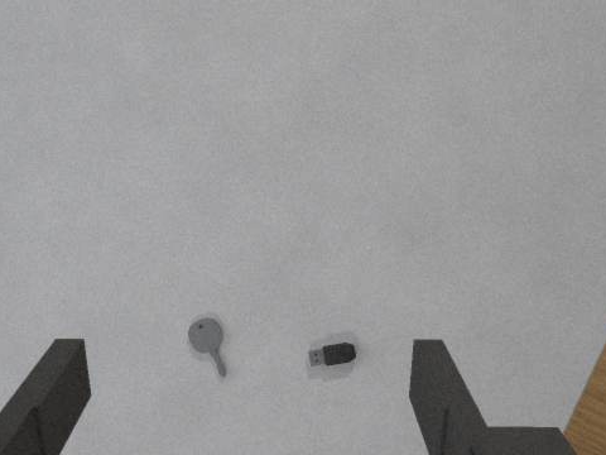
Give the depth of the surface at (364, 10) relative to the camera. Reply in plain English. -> The z-distance from the camera to the surface at (364, 10) is 47.9 cm.
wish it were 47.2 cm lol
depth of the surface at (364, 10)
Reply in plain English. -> The depth of the surface at (364, 10) is 47.9 cm.
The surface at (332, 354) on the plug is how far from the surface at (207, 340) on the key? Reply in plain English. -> A string stretched from the surface at (207, 340) on the key to the surface at (332, 354) on the plug would measure 10.2 cm.
